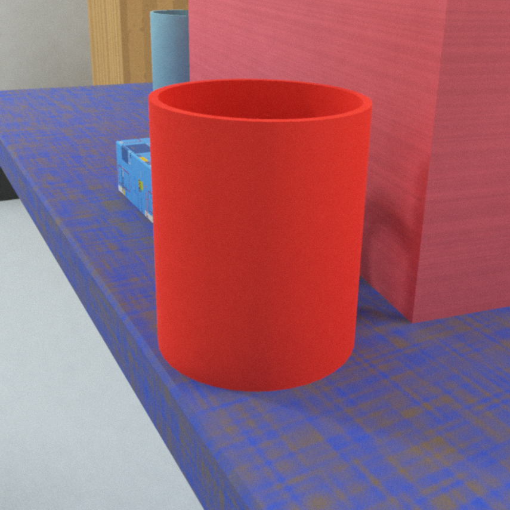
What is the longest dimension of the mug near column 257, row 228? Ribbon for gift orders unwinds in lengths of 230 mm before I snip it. Around 114 mm, longest side.
